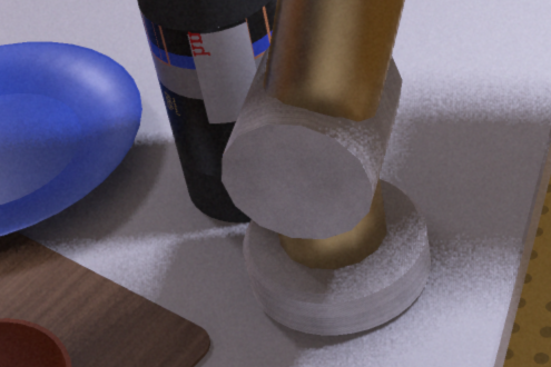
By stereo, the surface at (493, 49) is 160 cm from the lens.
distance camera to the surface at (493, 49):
160 cm
